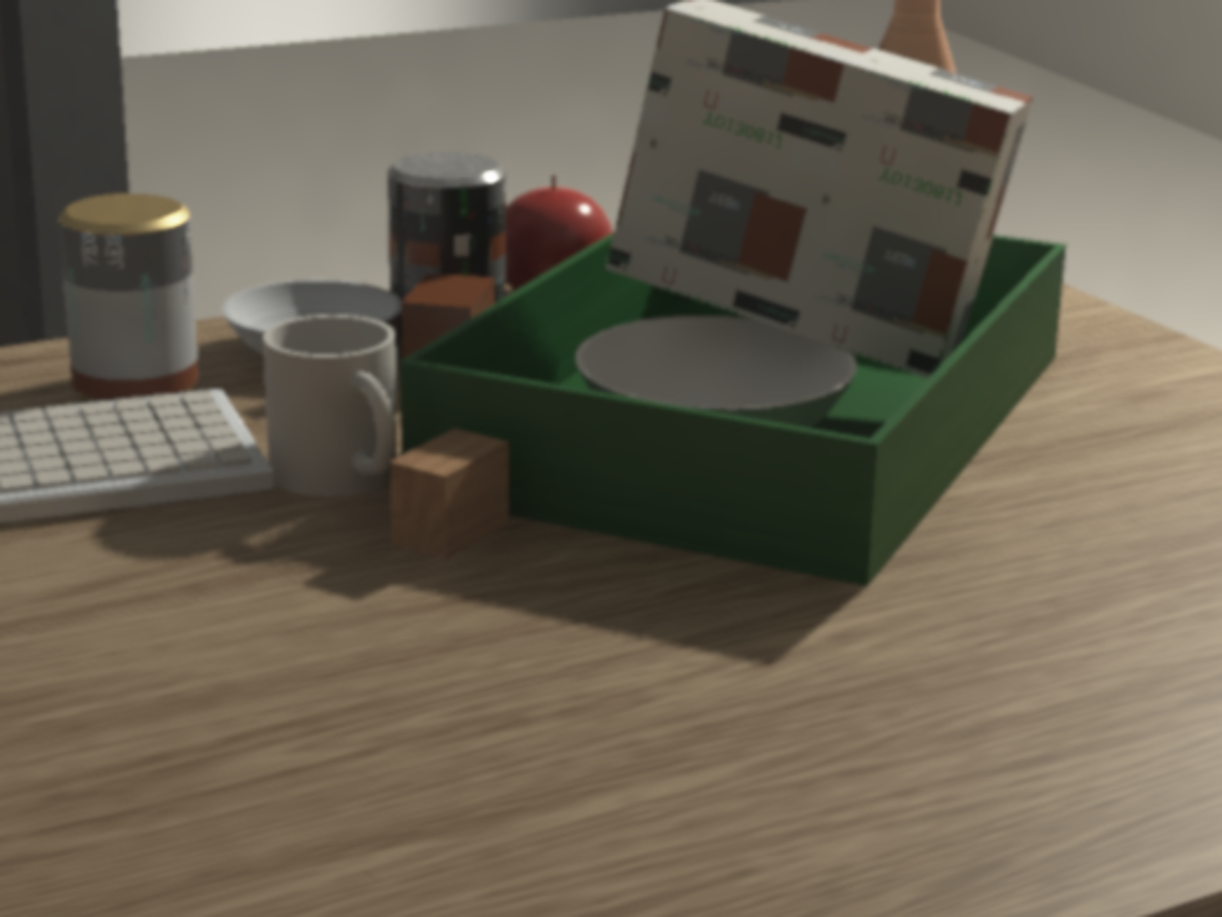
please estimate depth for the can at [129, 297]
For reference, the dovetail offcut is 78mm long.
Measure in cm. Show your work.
True size ≈ 7.1 cm
Opposite edges: (67, 300), (193, 291)
Size in pixels = √((193 − 67)² + (300 − 291)²) = 126 px
Focal length ≈ 2260 px
Depth = focal length × true size ÷ size in pixels = 2260 × 7.1 ÷ 126 = 127.3 cm
